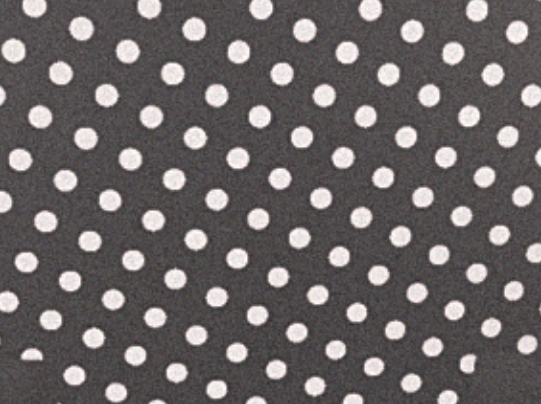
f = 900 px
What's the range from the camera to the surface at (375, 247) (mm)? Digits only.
285
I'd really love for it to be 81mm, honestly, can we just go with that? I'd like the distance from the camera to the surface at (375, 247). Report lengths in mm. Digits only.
285
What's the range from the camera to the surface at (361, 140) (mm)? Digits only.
274
